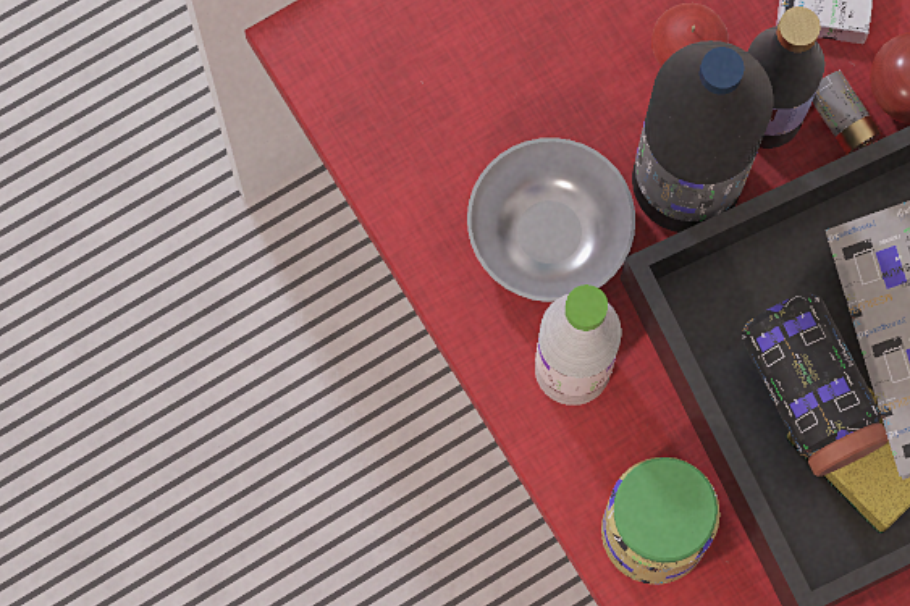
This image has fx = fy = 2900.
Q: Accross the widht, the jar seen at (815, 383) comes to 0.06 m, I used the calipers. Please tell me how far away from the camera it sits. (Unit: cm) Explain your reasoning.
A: True span ≈ 6.0 cm (from the question)
Edges: (774, 403), (854, 364)
Apparent span = √((854 − 774)² + (403 − 364)²) = 89 px
Depth = focal length × true span / apparent span = 2900 × 6.0 / 89 = 195.5 cm
